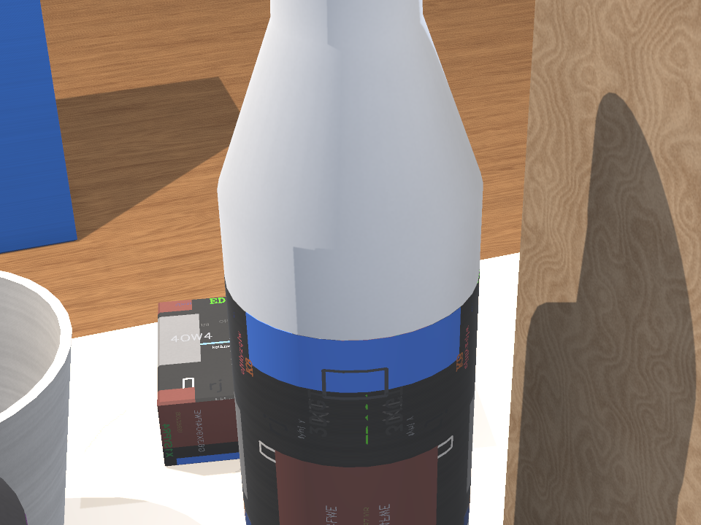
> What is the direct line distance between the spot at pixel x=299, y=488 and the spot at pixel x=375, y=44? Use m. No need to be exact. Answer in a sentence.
I get 0.11 meters.
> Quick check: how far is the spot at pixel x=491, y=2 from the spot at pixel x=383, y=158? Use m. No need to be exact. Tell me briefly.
Around 2.36 meters, point to point.
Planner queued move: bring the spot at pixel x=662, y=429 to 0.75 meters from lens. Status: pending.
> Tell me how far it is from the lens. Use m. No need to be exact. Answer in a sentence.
It's roughly 0.27 meters from the lens.
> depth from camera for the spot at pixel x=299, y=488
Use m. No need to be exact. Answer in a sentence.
It's roughly 0.29 meters from the lens.
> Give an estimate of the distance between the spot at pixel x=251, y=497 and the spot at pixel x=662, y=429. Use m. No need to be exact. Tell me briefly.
Estimated: 0.1 meters.
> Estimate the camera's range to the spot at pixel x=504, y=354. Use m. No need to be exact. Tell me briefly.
0.46 meters or so.
